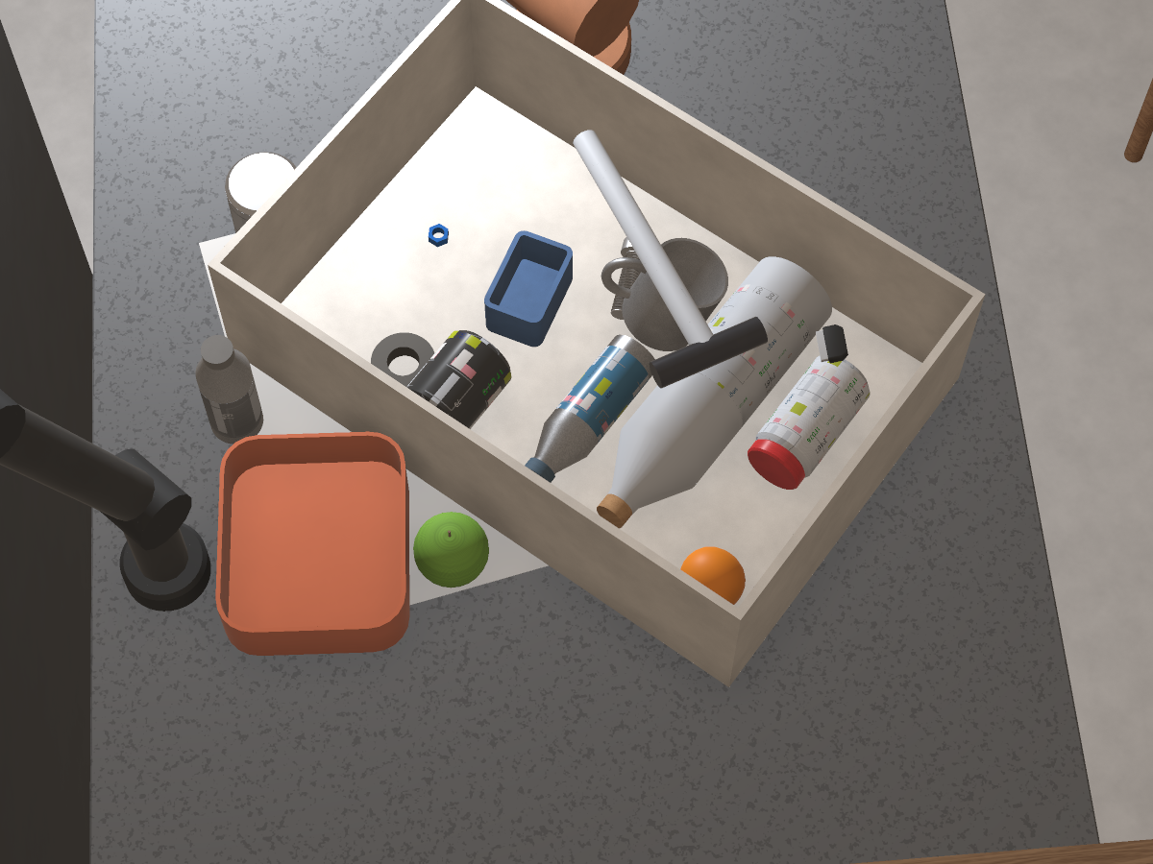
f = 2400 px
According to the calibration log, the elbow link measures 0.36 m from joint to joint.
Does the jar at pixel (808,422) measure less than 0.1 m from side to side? Yes
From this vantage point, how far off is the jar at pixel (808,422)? About 2.27 m
